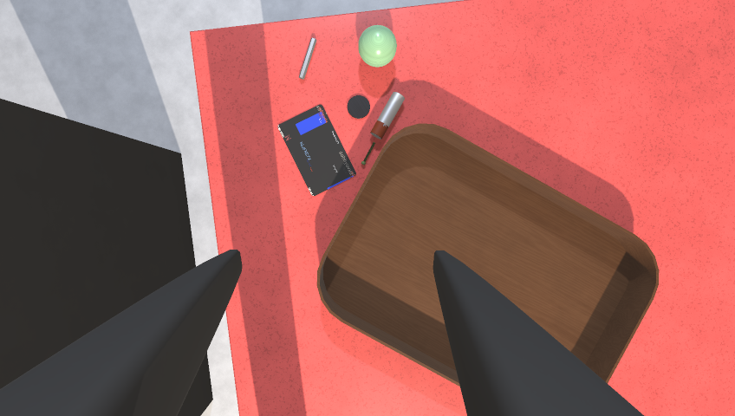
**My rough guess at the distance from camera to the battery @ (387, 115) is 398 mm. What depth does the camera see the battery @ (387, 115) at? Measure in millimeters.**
About 388 mm

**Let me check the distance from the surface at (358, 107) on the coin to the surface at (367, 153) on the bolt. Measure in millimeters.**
About 52 mm

